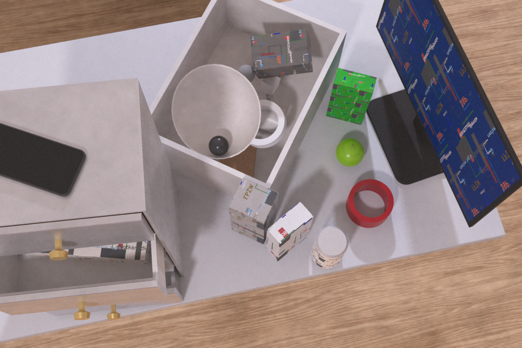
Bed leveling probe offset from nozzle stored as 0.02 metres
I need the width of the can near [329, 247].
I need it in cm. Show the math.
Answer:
Depth ≈ 136.8 cm
Edges: (315, 240), (343, 254)
Size in pixels = √((343 - 315)² + (254 - 240)²) = 31 px
Focal length ≈ 680 px
Real size = depth · size in pixels / focal length = 136.8 · 31 / 680 = 6.2 cm
